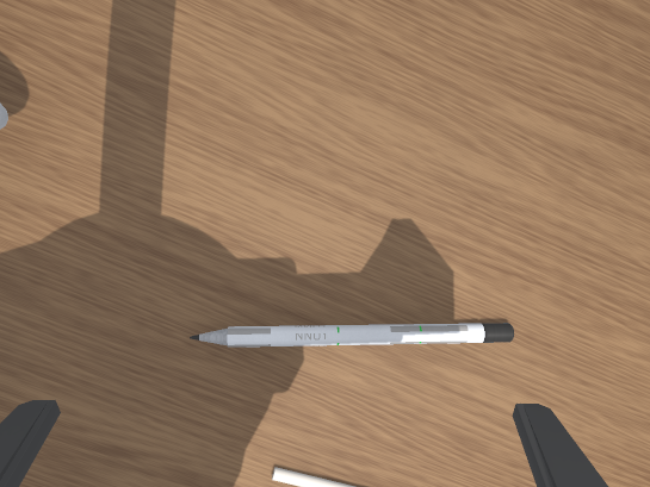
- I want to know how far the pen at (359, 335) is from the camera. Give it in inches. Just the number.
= 8.6
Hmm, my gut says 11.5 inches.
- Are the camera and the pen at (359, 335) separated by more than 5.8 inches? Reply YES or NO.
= YES.
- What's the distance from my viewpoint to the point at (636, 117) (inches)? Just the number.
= 9.3
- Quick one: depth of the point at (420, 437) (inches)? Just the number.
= 9.1
